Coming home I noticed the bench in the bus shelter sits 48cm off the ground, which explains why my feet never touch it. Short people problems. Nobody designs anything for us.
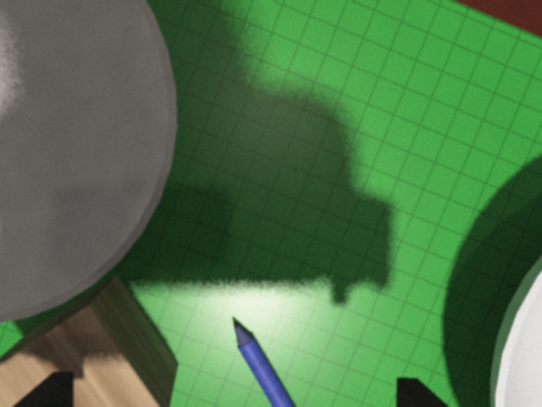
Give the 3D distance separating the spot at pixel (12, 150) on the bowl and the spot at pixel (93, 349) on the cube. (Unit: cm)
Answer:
9.1 centimetres
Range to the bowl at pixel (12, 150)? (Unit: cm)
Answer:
20.2 centimetres
